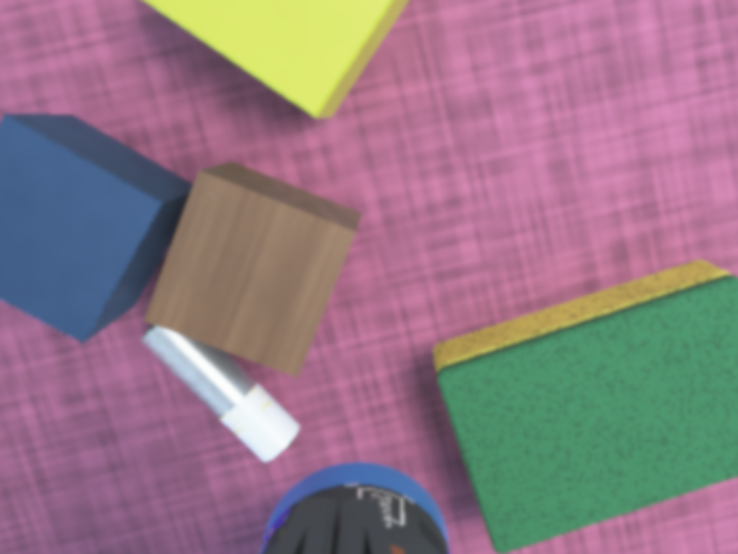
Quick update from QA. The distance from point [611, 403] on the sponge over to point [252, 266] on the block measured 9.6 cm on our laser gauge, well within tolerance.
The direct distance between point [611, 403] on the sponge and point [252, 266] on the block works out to 9.6 cm.
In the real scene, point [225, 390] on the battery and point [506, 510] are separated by 8 cm, point to point.
